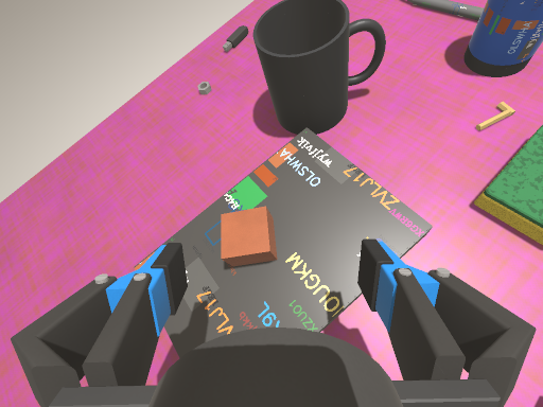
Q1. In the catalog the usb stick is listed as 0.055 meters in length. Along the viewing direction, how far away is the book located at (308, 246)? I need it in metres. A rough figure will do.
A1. Around 0.25 meters

